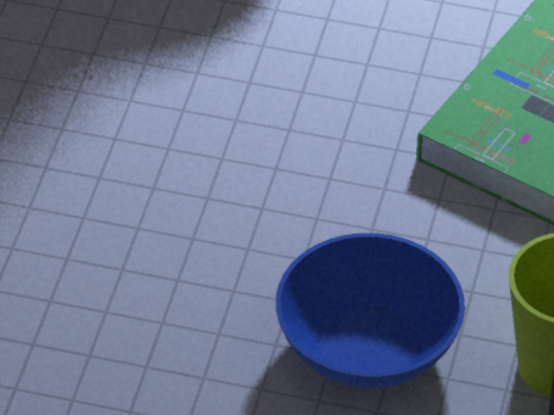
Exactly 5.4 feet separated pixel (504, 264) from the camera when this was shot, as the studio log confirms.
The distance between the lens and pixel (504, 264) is 5.4 feet.
